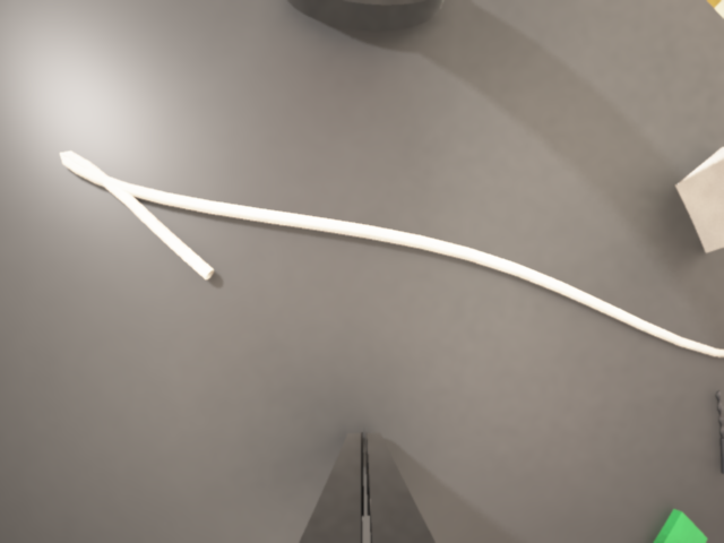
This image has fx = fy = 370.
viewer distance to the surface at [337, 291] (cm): 12.4
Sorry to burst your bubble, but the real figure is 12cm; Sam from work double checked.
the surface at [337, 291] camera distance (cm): 12
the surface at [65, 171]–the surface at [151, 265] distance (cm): 6.6
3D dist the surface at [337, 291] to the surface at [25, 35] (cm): 26.1
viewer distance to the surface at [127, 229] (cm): 11.6
